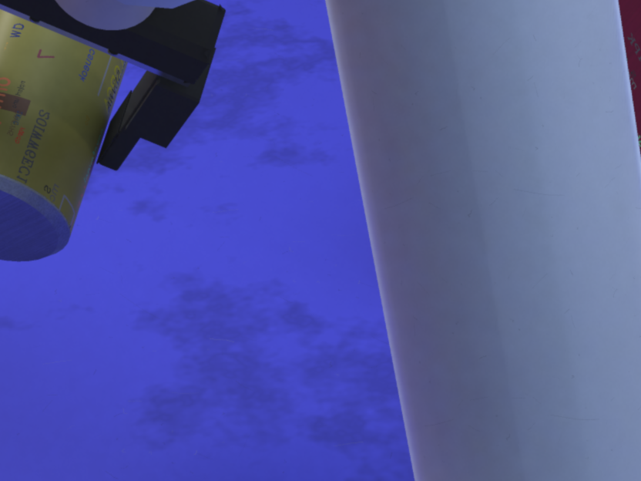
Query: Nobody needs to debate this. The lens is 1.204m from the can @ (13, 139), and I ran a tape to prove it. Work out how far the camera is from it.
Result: 1.204m
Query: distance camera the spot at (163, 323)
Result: 1.517m
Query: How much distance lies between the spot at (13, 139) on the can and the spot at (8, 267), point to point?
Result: 0.402m
